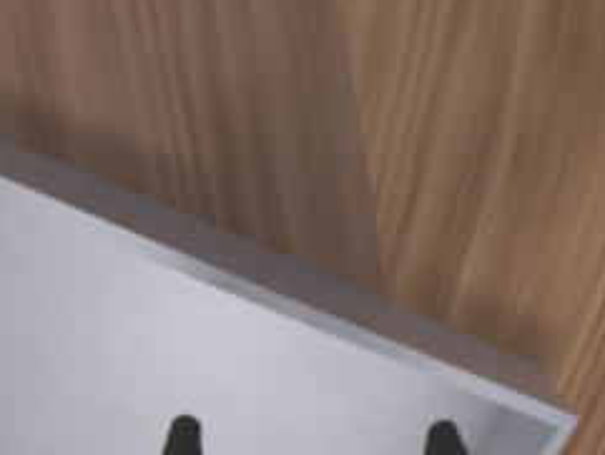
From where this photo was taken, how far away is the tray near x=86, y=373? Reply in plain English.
Its depth is about 21.6 cm.
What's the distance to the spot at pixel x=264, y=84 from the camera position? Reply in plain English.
19.6 cm.
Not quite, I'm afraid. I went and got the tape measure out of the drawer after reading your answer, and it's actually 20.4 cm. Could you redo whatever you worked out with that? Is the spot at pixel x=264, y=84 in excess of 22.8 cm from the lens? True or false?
false
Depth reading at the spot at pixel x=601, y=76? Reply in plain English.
20.6 cm from the camera.
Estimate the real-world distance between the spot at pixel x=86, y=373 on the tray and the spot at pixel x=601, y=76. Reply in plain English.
It comes to 23.6 cm.
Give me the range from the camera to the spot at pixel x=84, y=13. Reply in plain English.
Depth: 19.5 cm.
